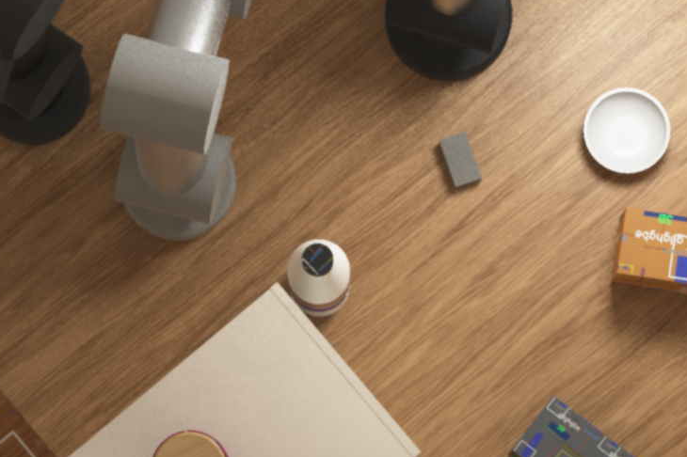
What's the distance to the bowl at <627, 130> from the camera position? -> Approximately 3.41 metres.
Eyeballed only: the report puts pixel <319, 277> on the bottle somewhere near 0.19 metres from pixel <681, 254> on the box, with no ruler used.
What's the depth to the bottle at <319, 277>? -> Approximately 3.19 metres.
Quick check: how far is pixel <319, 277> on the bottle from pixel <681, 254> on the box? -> Approximately 0.38 metres.
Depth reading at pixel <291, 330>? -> Approximately 3.14 metres.
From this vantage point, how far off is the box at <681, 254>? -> Approximately 3.32 metres.
